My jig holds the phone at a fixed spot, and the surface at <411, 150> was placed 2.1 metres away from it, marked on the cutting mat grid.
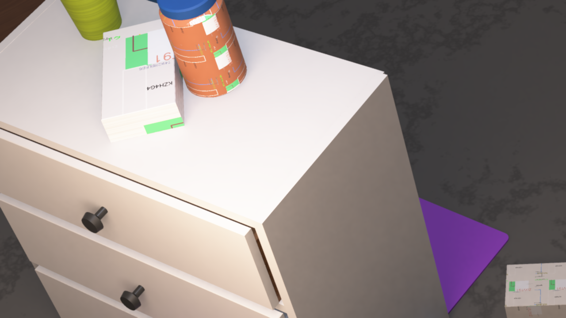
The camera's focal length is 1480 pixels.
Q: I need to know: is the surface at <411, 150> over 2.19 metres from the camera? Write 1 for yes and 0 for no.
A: 0
